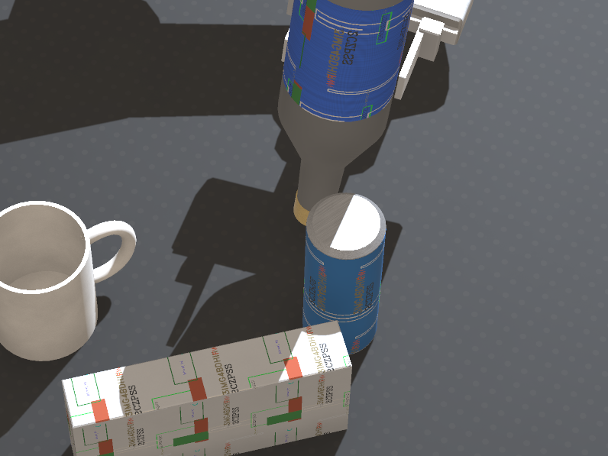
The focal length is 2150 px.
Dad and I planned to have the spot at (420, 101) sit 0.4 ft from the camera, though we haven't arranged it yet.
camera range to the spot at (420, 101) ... 5.4 ft.
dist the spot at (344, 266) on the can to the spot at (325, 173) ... 0.3 ft.
